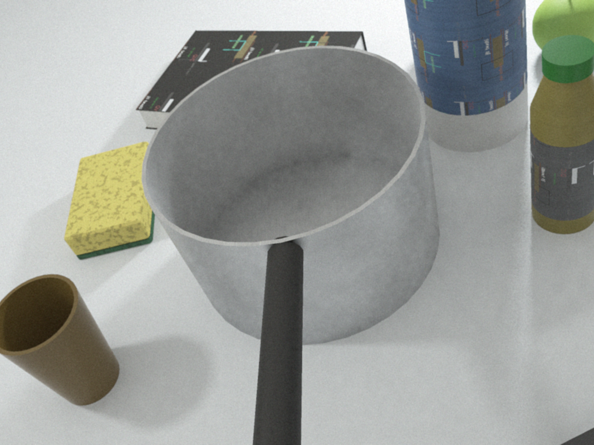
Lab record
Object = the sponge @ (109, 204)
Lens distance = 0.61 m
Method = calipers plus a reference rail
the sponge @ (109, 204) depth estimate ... 0.61 m
